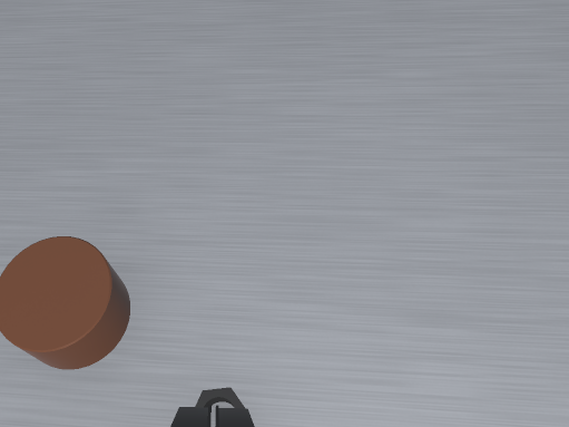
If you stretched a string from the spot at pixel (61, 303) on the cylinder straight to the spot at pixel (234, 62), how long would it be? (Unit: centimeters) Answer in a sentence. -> I get 13.5 centimeters.
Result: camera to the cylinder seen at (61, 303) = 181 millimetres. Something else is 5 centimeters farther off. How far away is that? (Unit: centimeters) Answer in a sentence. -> That comes to 23.1 centimeters.
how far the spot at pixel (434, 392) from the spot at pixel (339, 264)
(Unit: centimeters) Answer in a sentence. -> It comes to 5.3 centimeters.
